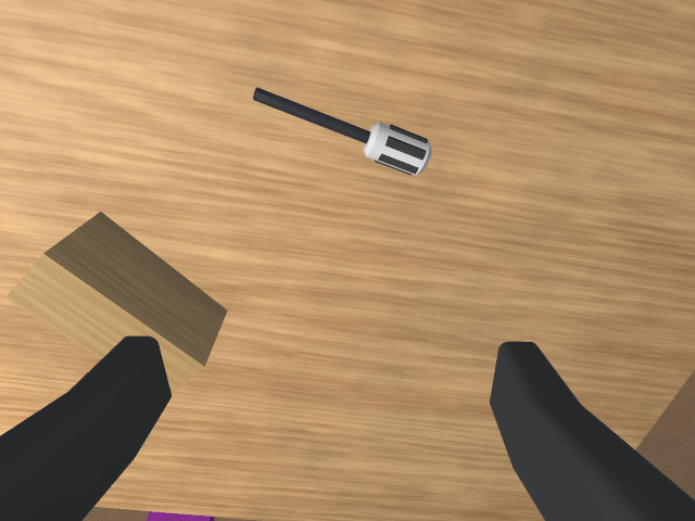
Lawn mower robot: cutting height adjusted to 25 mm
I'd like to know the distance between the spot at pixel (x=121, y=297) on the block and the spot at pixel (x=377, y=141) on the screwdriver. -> 191 mm.
